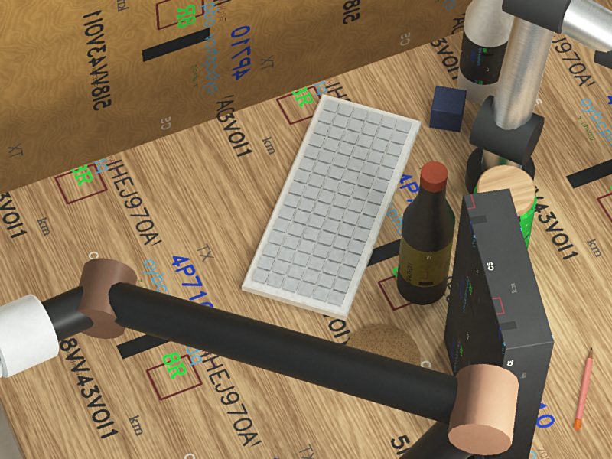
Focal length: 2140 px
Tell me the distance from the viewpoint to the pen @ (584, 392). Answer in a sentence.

I'd say 2.47m.

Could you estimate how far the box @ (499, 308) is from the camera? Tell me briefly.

2.19m, roughly.

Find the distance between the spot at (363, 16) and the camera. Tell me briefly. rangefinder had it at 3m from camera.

Depth: 3m.

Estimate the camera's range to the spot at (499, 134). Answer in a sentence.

It's 2.48m away.

